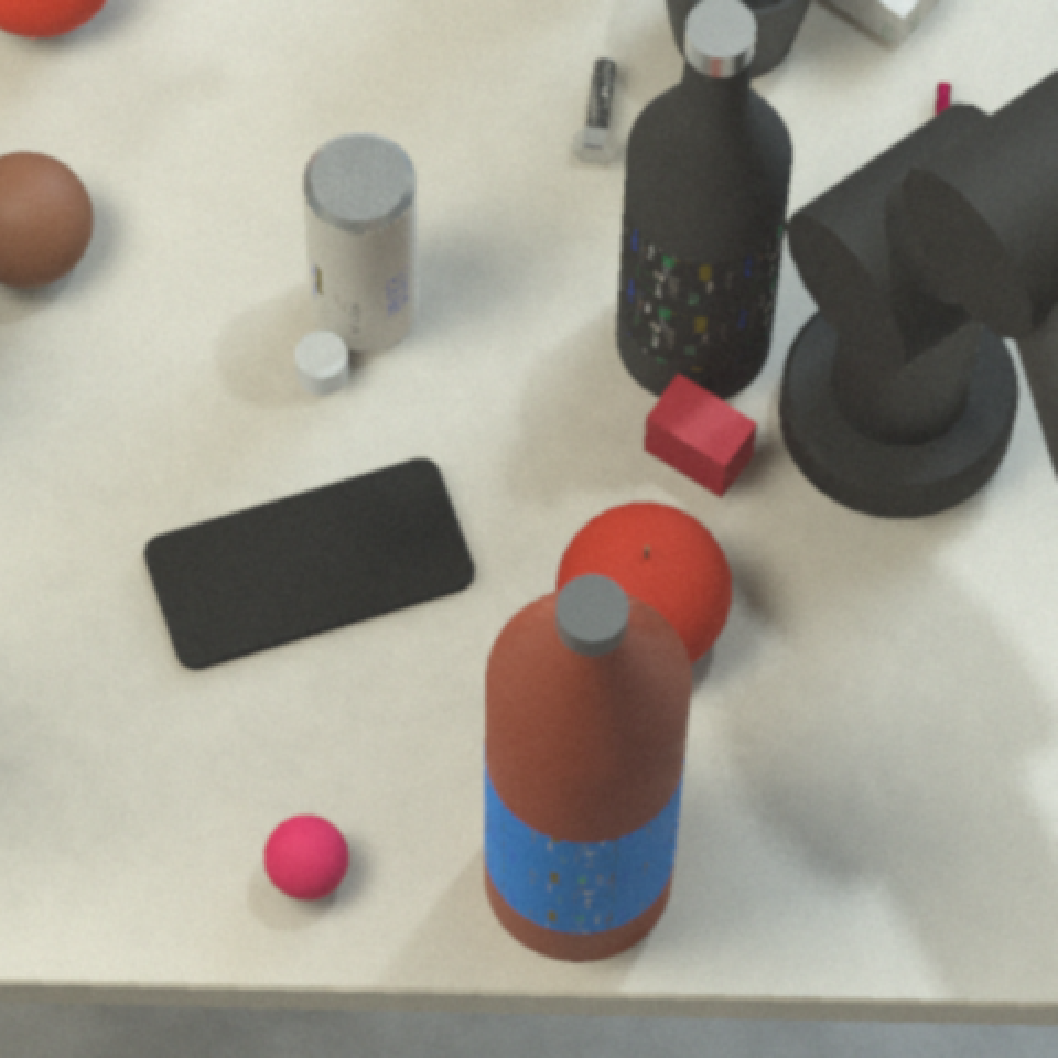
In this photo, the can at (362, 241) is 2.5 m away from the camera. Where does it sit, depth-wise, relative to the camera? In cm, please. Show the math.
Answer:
Distance from the camera ≈ 250.0 cm, as given
So the depth is 250.0 cm.
